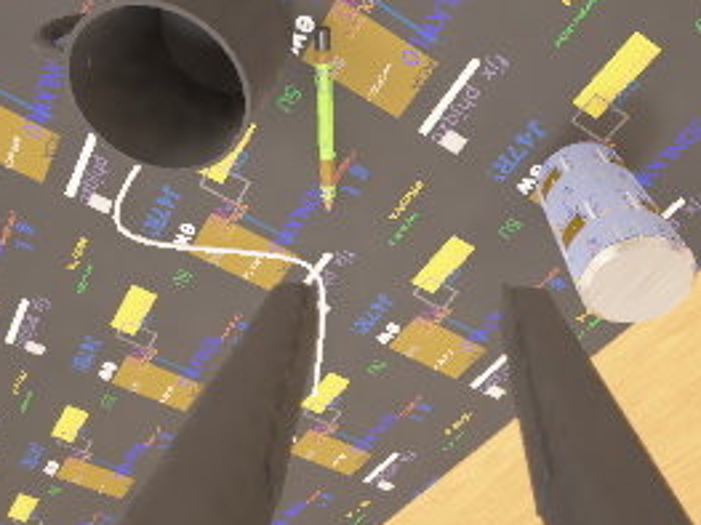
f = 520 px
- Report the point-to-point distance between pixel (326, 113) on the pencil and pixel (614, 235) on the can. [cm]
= 20.4
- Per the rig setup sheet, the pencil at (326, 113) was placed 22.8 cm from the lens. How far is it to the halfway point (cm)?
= 11.4
